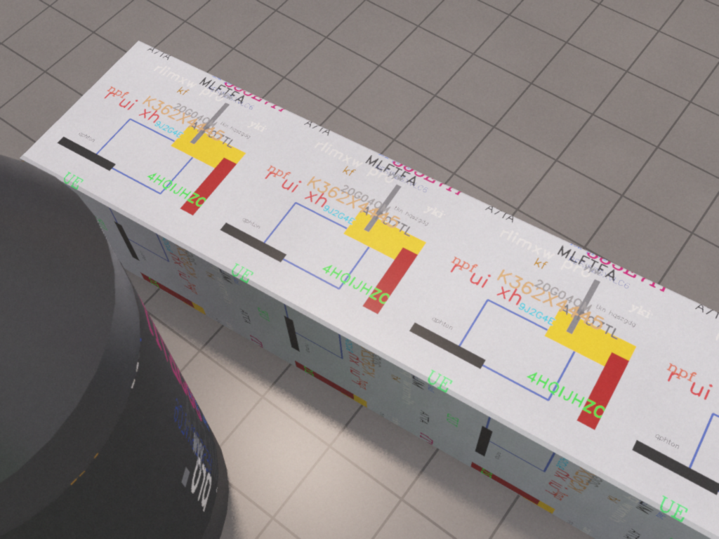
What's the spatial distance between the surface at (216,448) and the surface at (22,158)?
~8.8 cm.
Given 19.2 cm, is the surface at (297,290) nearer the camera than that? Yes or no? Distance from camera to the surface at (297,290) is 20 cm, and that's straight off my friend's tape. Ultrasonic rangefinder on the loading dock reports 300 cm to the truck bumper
No.
